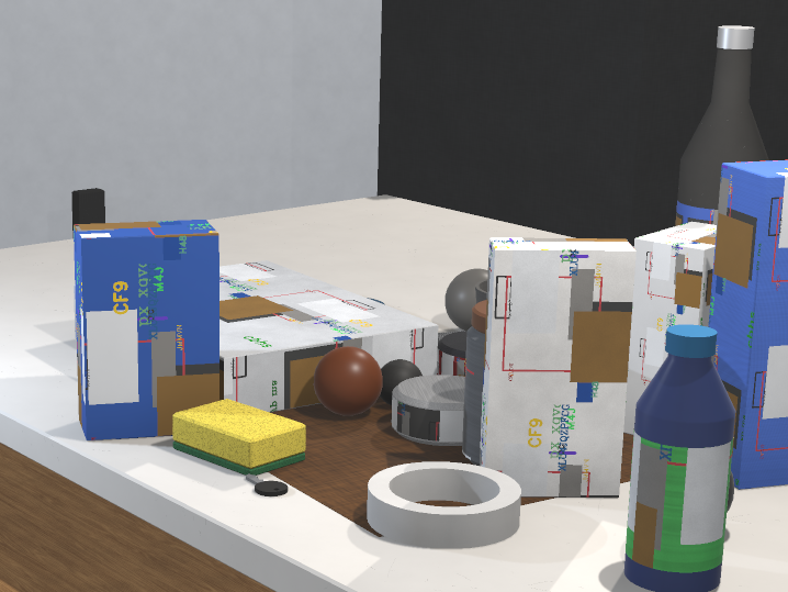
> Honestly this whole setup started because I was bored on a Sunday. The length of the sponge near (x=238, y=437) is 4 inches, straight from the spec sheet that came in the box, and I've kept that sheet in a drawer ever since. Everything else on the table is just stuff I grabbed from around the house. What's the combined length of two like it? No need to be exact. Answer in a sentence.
That would be 8 inches.
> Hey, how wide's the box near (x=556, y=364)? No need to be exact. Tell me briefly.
4 inches wide.
